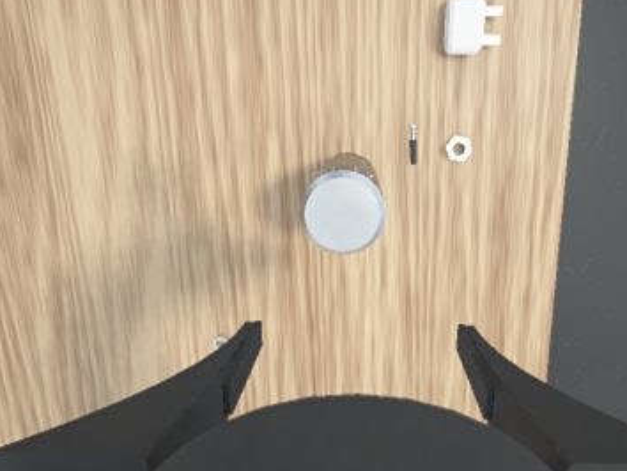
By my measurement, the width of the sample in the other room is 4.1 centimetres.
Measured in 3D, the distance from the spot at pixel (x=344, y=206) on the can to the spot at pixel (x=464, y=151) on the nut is 16.3 centimetres.
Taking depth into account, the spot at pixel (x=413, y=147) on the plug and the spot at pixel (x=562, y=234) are 109.1 centimetres apart.
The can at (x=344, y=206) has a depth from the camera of 24.6 centimetres.
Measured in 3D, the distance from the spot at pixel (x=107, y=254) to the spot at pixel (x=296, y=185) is 19.3 centimetres.
